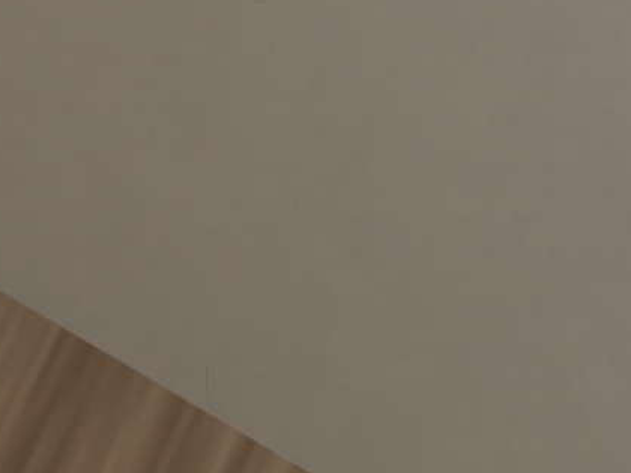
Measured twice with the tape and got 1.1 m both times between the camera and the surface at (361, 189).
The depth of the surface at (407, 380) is 1.116 m.
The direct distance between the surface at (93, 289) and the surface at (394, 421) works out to 0.071 m.
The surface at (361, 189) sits 1.1 m from the camera.
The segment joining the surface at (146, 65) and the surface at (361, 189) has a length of 0.049 m.
